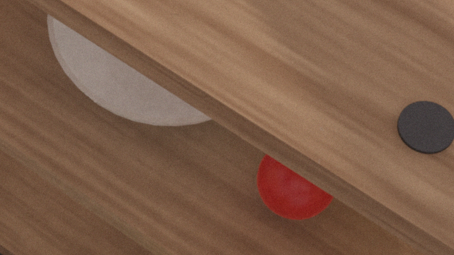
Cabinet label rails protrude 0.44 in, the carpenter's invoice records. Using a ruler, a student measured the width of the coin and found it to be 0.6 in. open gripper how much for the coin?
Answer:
0.6 in
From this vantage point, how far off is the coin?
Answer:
13.5 in
